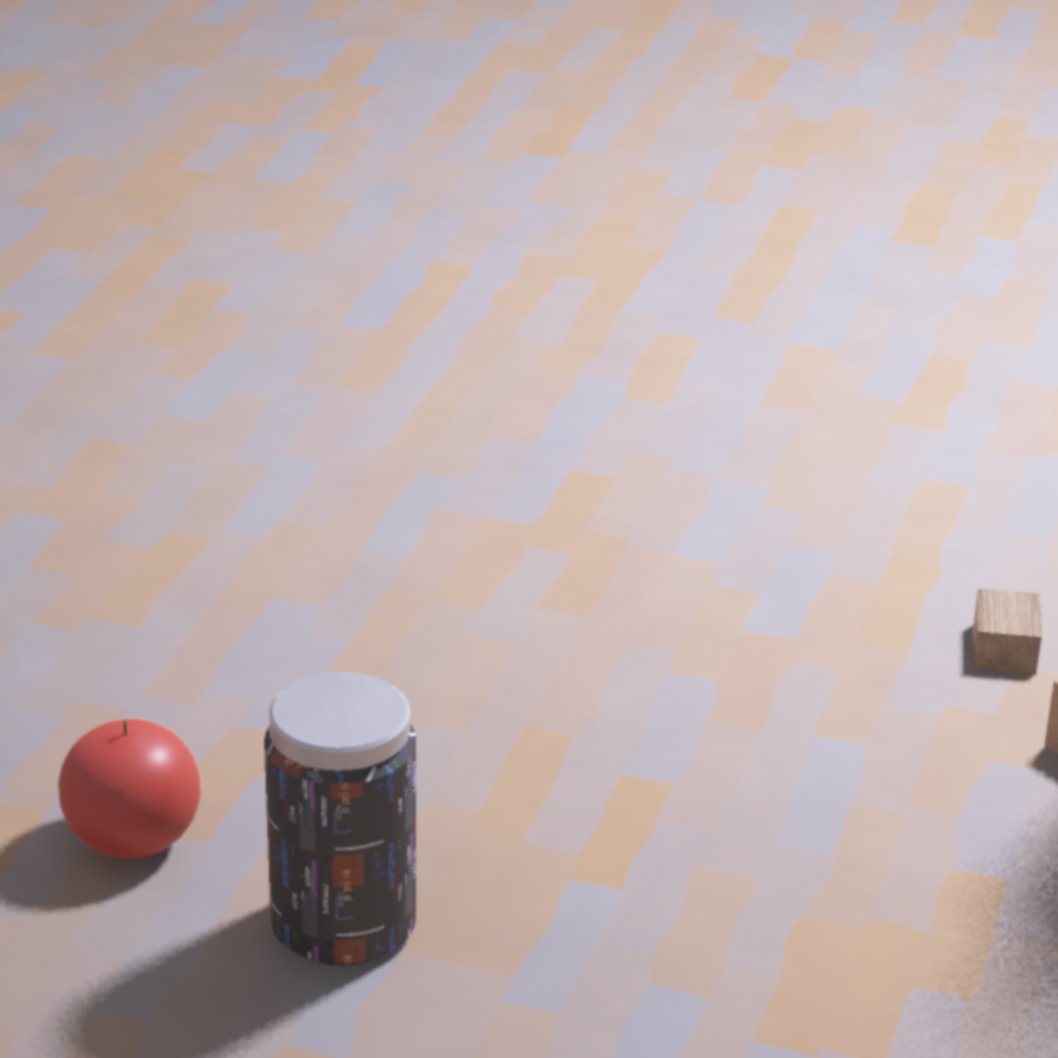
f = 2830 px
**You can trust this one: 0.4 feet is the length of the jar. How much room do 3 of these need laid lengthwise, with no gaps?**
1.2 feet

